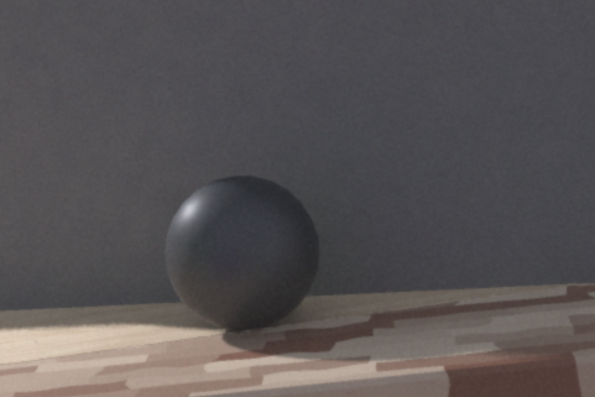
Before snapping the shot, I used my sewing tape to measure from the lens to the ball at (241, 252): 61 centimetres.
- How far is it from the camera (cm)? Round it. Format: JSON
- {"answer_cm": 61}
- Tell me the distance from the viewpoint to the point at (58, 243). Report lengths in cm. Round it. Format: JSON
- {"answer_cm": 72}
